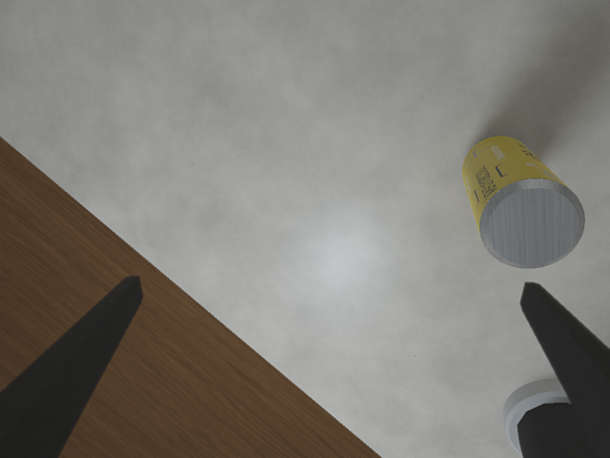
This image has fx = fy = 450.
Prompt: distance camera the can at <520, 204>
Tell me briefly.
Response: 242 millimetres from the camera.

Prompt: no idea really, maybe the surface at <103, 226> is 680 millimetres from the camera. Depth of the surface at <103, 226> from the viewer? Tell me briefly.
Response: 1418 millimetres or so.

